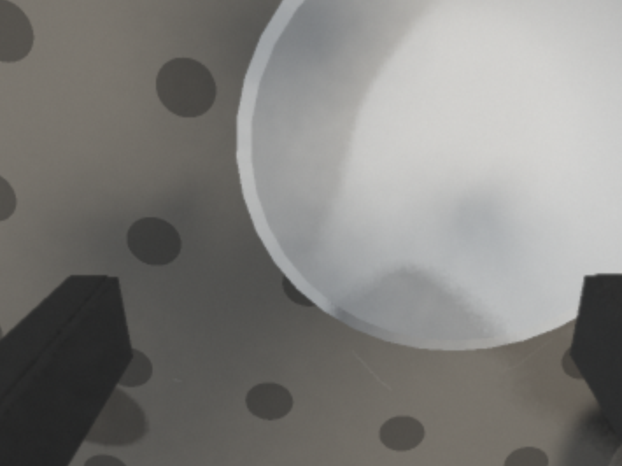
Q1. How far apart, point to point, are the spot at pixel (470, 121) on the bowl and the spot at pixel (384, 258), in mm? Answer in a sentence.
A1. Going straight from the spot at pixel (470, 121) on the bowl to the spot at pixel (384, 258) covers 41 mm.

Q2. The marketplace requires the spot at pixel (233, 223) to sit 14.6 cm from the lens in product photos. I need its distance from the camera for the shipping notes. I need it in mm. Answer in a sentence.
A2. In camera coordinates, the spot at pixel (233, 223) has a depth of 147 mm.

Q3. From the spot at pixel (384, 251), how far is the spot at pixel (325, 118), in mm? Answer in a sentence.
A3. The segment joining the spot at pixel (384, 251) and the spot at pixel (325, 118) has a length of 38 mm.

